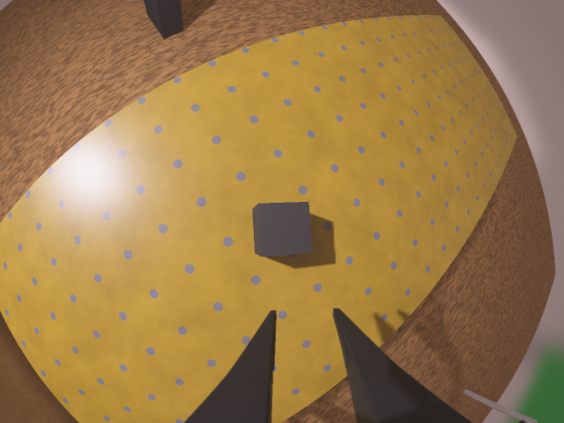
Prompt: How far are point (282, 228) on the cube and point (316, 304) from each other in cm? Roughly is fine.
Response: 13

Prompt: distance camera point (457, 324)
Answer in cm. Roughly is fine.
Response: 154

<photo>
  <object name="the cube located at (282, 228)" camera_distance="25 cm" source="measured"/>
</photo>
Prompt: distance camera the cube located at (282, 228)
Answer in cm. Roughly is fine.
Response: 25

